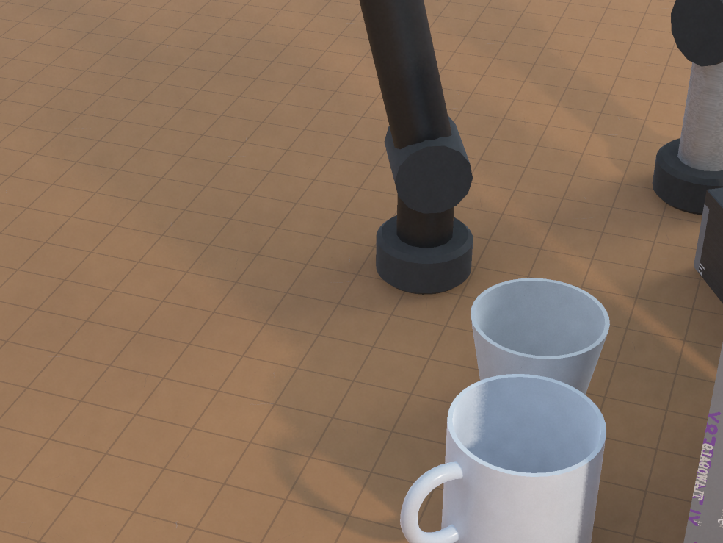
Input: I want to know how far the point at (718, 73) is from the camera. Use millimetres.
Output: 1081
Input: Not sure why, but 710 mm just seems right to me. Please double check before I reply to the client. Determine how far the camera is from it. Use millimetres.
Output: 1081
